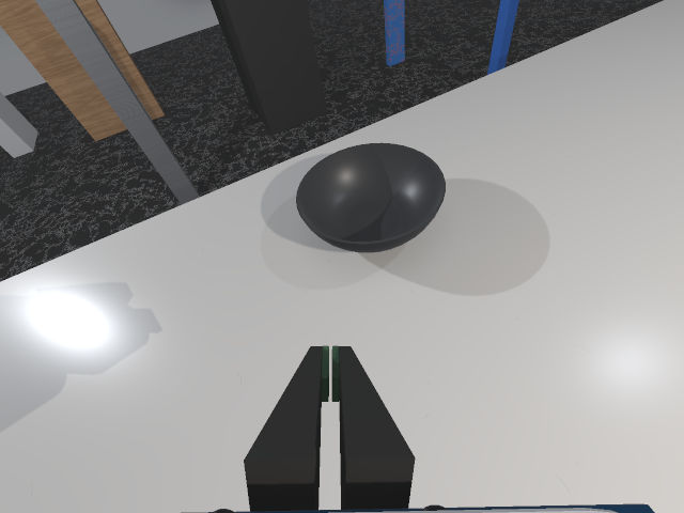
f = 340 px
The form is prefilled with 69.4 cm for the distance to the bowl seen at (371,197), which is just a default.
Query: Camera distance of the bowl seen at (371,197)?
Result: The bowl seen at (371,197) sits about 42.9 cm away.
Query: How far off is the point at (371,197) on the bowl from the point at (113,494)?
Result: approx 38.1 cm
